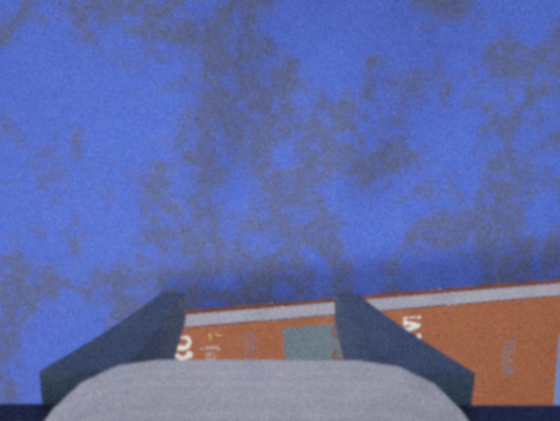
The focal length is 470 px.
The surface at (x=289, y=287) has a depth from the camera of 18 cm.
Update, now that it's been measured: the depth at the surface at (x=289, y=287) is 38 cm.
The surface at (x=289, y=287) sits 38 cm from the camera.
